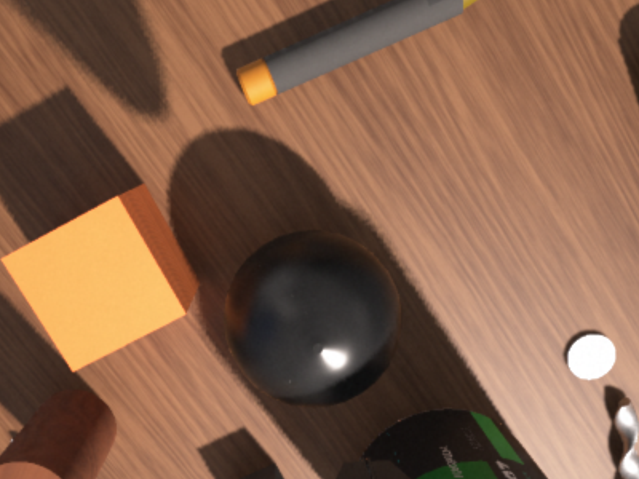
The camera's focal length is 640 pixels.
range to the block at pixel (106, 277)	193 millimeters.
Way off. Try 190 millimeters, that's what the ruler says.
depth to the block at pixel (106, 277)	190 millimeters.
